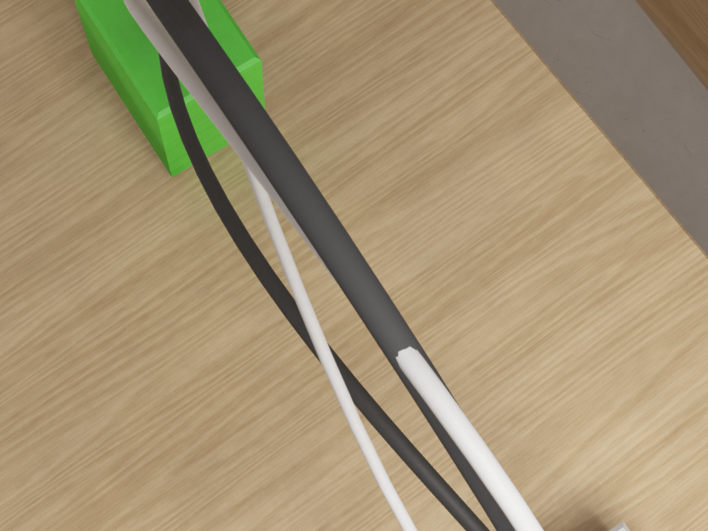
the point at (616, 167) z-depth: 72.7 centimeters
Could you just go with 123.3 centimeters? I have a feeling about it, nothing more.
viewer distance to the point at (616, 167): 72.7 centimeters
